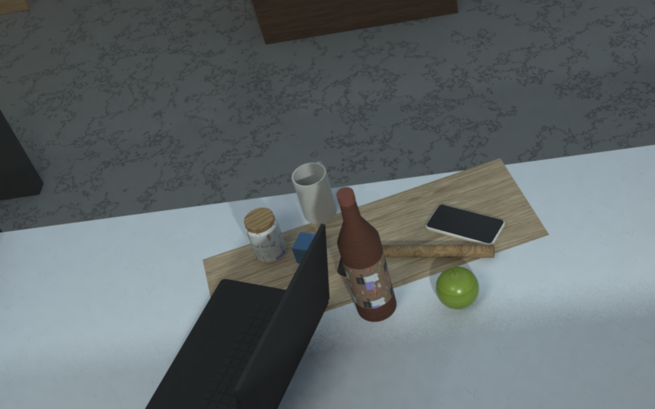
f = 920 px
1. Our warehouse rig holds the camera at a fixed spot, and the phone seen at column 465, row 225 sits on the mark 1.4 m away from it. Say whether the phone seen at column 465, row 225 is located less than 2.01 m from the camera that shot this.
Yep
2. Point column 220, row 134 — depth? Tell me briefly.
2.5 m from the camera.
